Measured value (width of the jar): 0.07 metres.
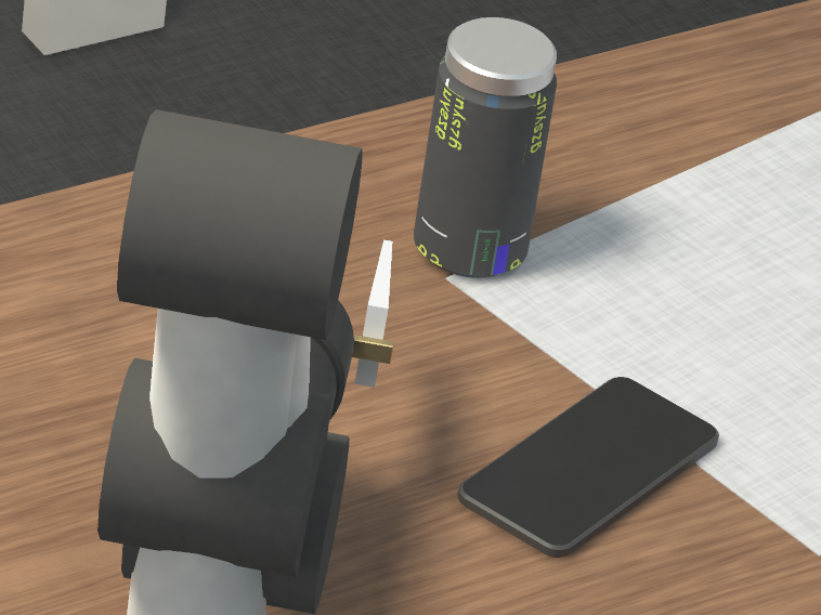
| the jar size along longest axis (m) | 0.16 |
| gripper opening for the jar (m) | 0.07 |
